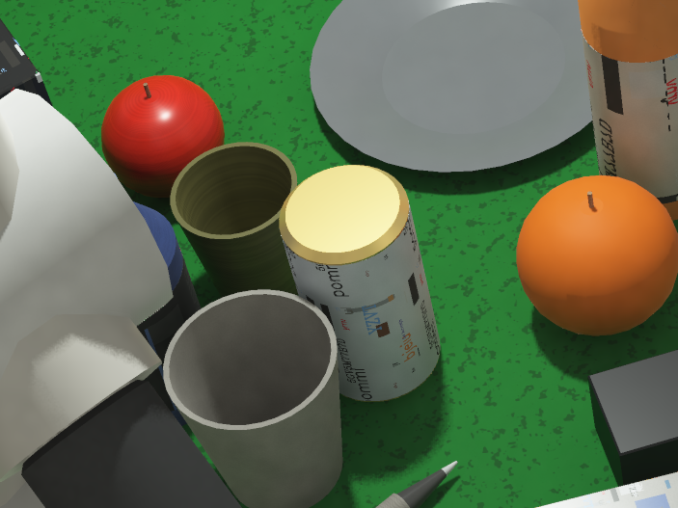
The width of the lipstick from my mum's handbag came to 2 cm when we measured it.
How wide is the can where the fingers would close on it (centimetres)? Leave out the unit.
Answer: 6.1
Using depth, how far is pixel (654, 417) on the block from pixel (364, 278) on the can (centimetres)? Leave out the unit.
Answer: 15.7
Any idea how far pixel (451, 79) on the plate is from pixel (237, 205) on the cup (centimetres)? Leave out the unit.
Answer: 16.6
